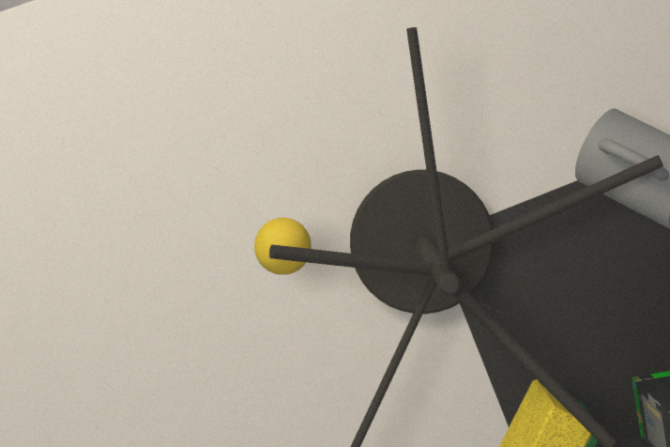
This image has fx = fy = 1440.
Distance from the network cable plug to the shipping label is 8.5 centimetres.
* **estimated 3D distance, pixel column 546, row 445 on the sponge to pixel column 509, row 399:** 26.7 centimetres.
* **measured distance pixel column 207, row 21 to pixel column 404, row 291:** 29.7 centimetres.
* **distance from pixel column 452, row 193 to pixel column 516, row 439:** 26.3 centimetres.
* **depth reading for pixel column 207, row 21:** 126.8 centimetres.
